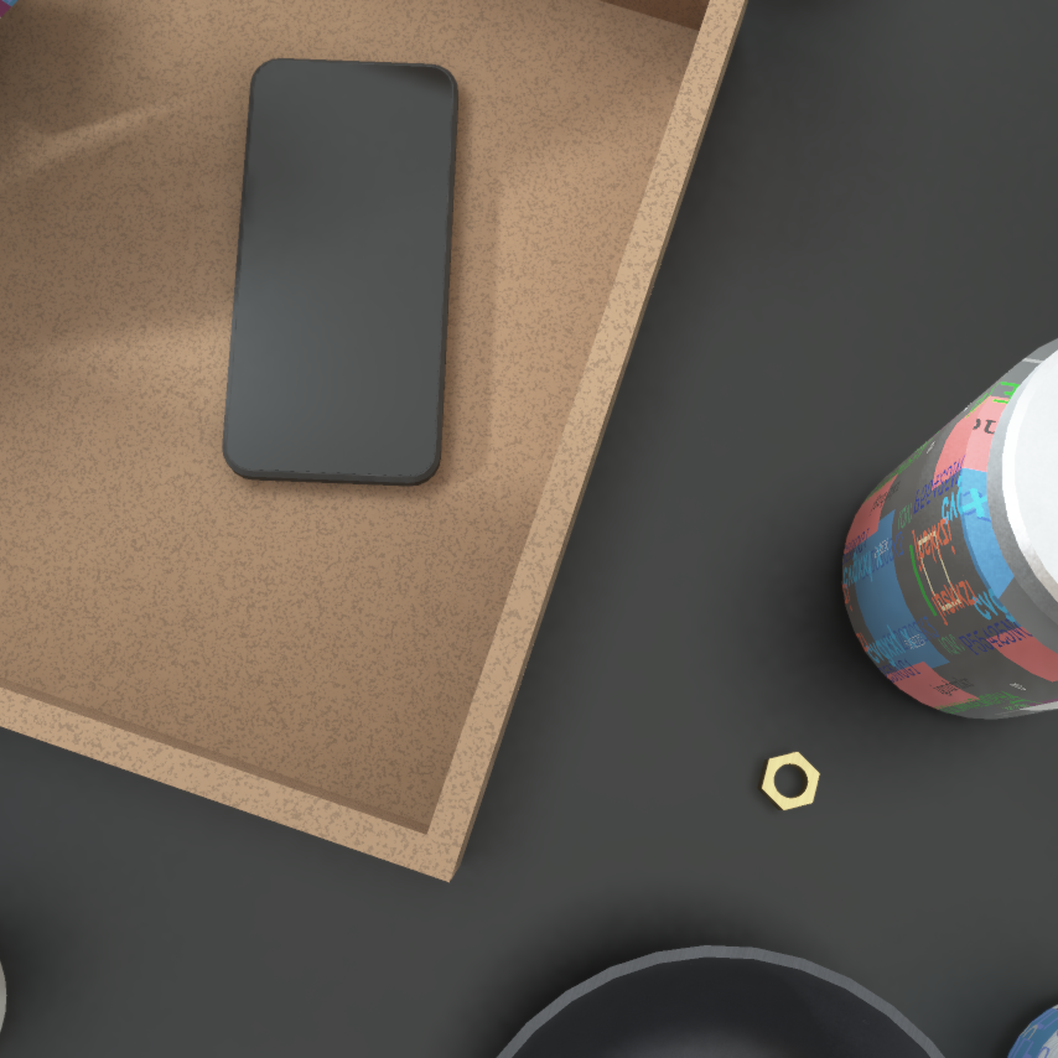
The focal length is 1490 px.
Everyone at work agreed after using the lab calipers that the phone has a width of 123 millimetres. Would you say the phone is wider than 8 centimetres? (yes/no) Yes.
